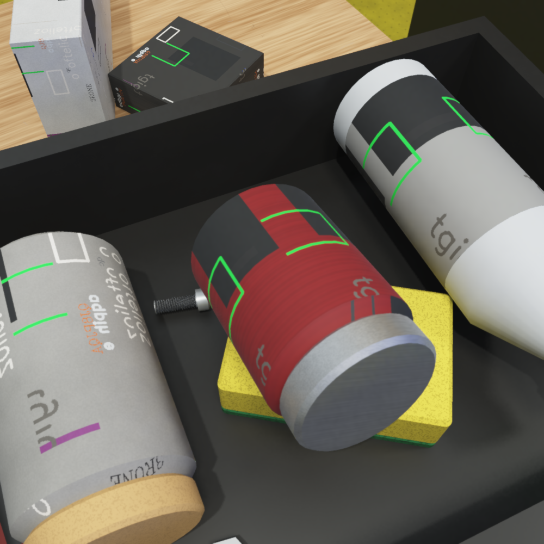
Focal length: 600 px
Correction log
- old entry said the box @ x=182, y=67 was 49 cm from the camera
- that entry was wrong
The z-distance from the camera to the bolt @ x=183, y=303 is 33 cm.
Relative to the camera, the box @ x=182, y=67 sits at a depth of 41 cm.
